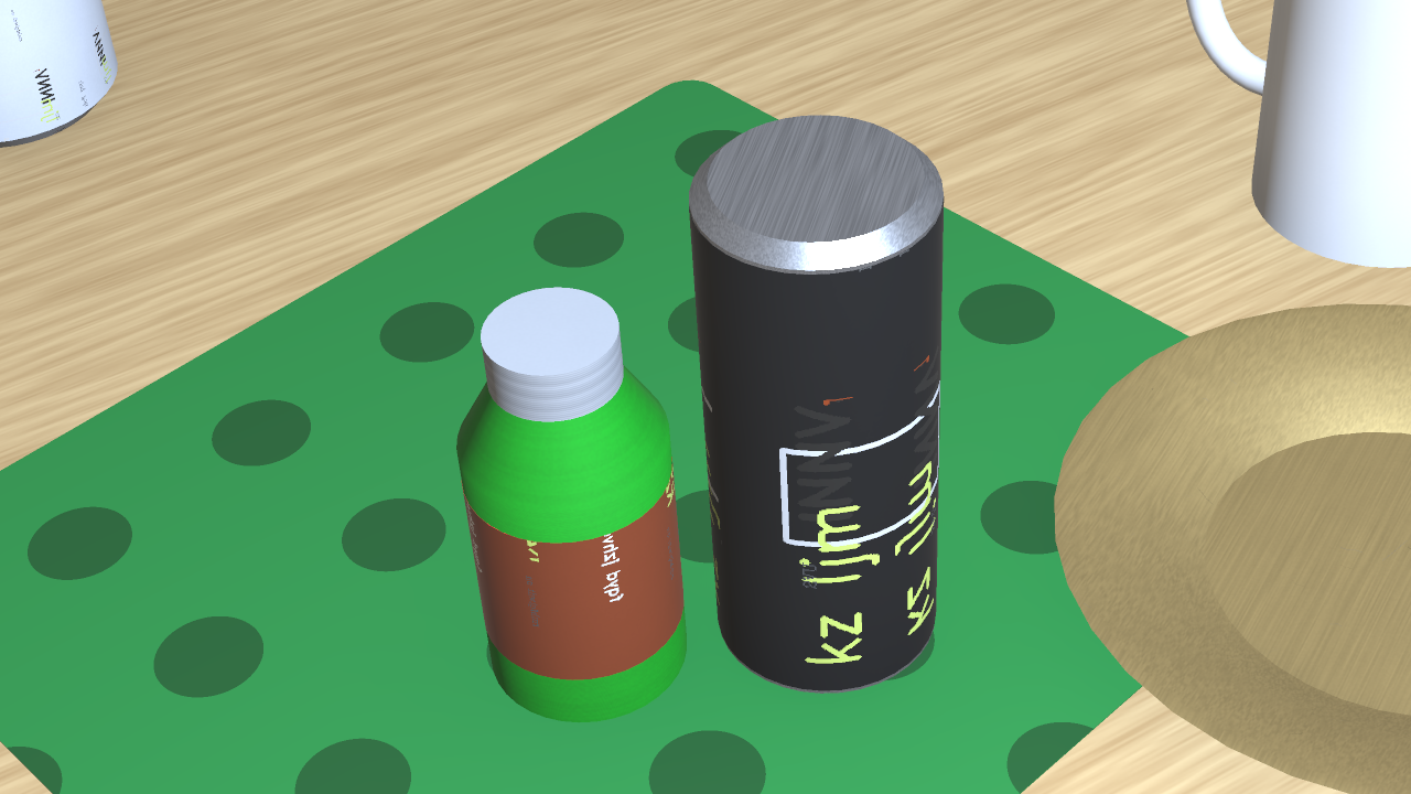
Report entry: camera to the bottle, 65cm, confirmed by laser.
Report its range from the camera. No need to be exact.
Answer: 65cm.
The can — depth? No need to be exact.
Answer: 63cm.
